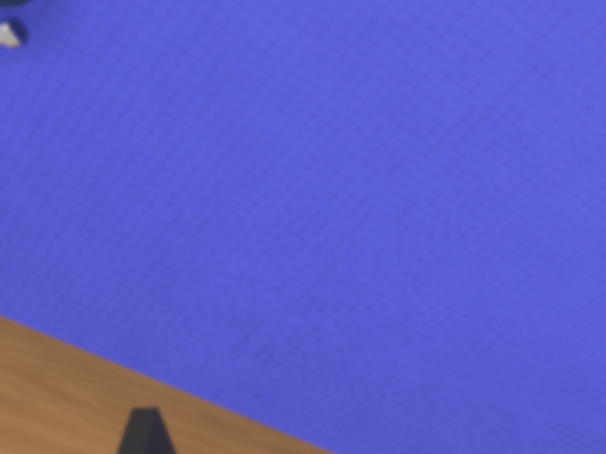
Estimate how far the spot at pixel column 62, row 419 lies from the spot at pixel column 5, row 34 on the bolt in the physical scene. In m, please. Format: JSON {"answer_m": 0.585}
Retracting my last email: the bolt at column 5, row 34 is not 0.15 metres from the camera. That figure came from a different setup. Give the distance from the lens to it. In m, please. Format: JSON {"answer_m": 0.453}
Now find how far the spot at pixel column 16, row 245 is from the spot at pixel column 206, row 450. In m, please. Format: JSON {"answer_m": 0.506}
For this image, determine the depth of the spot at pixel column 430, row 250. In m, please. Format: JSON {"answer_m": 0.54}
